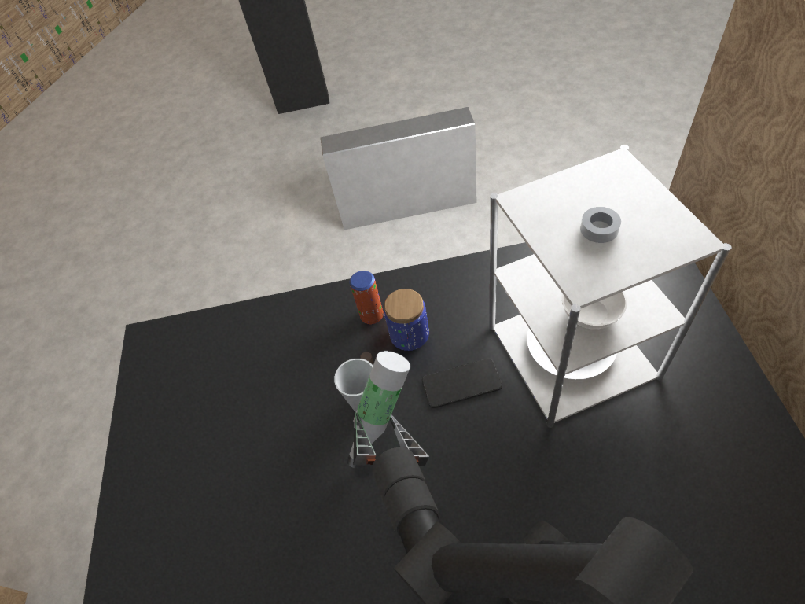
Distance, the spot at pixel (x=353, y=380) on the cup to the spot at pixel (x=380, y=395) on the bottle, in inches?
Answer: 7.4
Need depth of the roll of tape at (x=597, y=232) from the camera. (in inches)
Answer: 32.3
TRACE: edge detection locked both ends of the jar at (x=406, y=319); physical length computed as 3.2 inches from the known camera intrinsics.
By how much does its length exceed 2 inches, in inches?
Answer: 1.2
